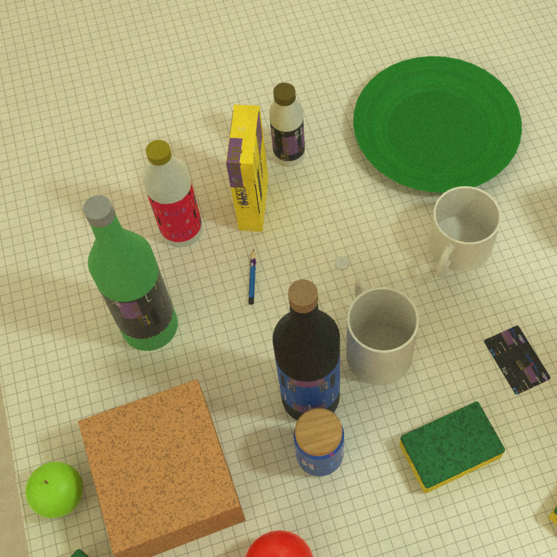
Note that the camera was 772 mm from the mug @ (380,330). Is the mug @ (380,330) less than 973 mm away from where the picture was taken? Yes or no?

Yes

